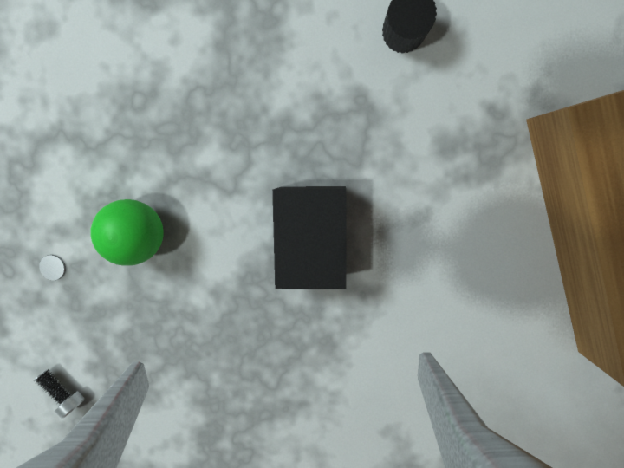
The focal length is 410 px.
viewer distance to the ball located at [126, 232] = 25 centimeters
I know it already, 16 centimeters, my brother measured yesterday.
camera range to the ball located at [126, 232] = 16 centimeters
